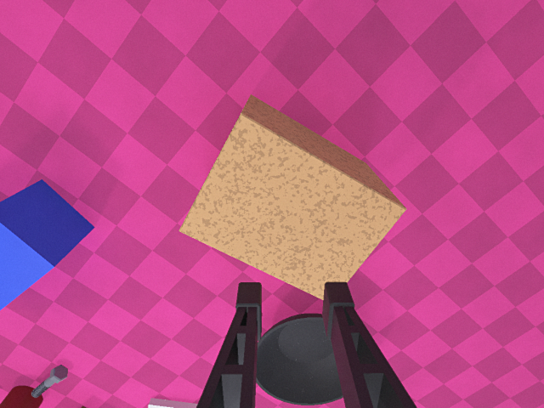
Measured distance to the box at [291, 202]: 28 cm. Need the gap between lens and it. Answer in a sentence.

It's 28 cm away.

